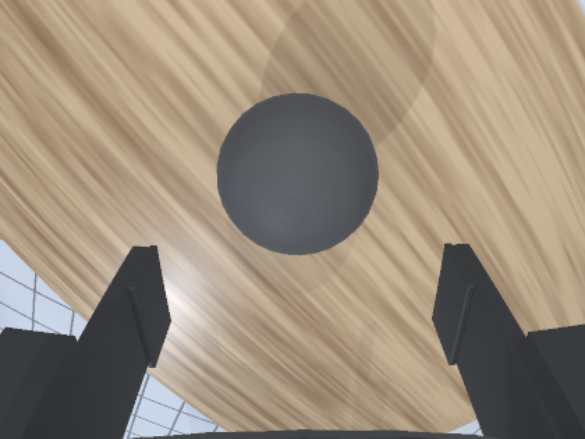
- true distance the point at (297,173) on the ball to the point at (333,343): 13 cm
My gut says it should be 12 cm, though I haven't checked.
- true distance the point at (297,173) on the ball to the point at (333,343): 13 cm
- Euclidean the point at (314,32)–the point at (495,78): 7 cm
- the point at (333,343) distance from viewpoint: 24 cm
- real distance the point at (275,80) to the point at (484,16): 9 cm
